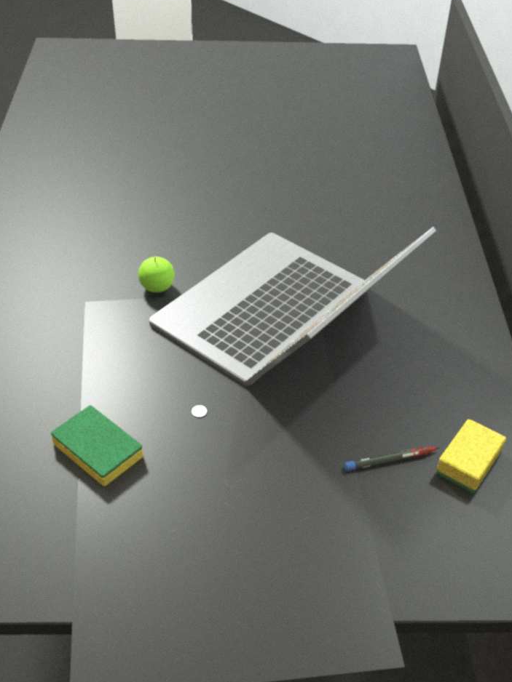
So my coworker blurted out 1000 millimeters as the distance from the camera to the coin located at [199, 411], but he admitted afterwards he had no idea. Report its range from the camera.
1238 millimeters.
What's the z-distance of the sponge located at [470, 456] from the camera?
1148 millimeters.
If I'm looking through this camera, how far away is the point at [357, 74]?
2006 millimeters.
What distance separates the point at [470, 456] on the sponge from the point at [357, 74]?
1162 millimeters.
